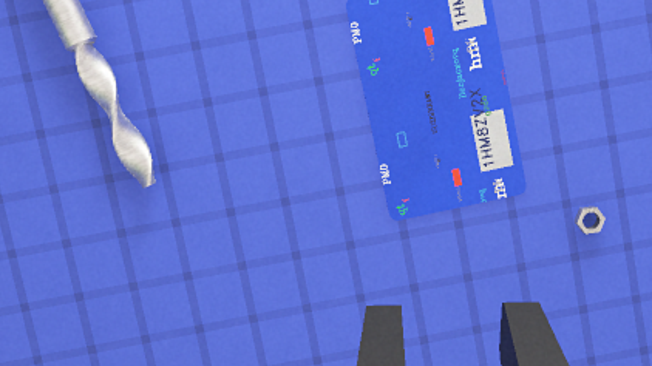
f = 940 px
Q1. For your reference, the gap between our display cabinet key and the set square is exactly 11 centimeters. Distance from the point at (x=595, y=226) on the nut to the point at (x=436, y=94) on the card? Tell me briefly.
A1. 8 centimeters

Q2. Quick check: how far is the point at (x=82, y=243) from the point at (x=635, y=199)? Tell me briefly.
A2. About 21.4 centimeters.

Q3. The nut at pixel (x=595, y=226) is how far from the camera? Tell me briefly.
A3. Looks like 35.8 centimeters.

